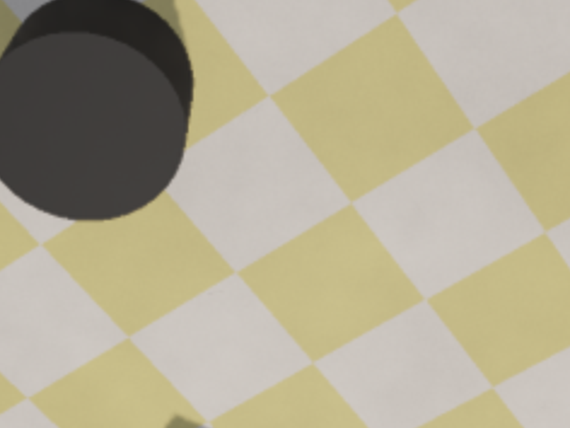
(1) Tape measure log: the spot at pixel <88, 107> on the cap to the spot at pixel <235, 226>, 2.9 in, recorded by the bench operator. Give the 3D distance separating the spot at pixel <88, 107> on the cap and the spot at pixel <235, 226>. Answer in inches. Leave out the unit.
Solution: 2.9
